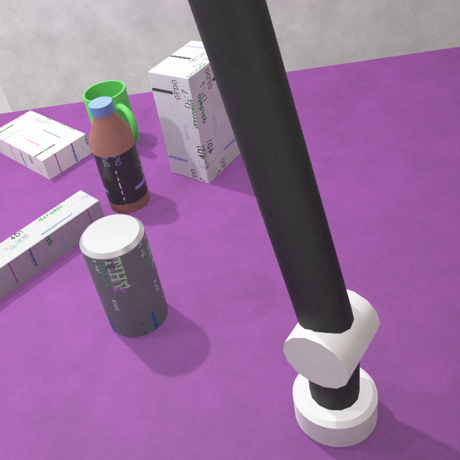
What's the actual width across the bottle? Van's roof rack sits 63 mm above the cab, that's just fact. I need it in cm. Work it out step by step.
Depth ≈ 76.7 cm
Edge pixels: (95, 161), (136, 148)
Size in pixels = √((136 - 95)² + (161 - 148)²) = 43 px
Focal length ≈ 600 px
Actual size = depth · size in pixels / focal length = 76.7 · 43 / 600 = 5.5 cm
